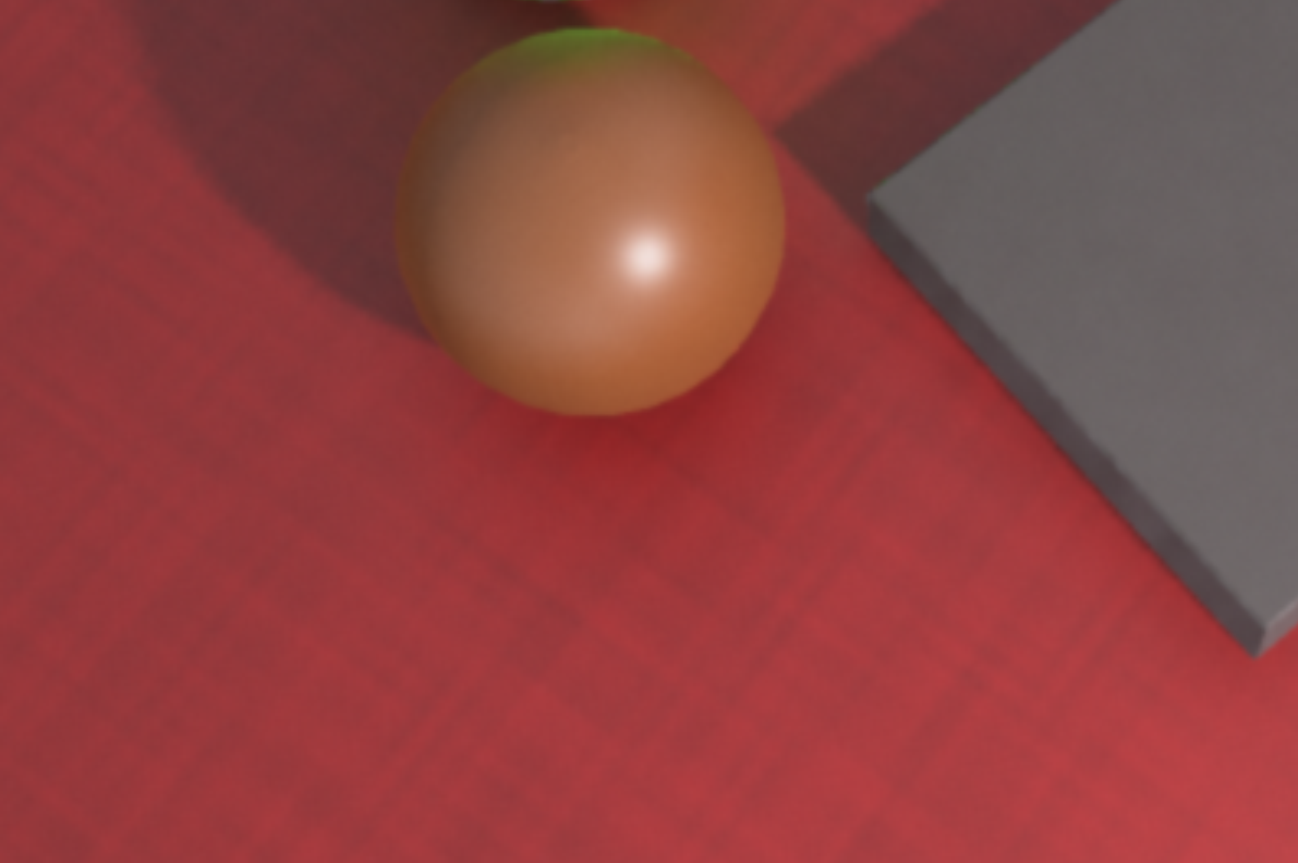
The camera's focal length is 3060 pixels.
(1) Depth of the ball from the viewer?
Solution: 19.4 inches
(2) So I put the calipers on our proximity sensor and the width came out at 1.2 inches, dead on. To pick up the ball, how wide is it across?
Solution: 2.6 inches
